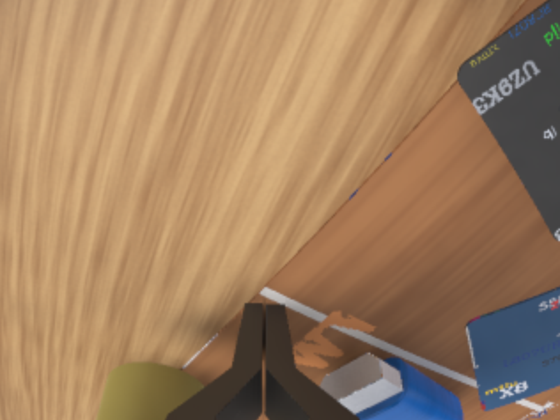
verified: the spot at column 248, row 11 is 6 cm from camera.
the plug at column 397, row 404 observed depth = 9 cm.
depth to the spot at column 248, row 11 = 6 cm.
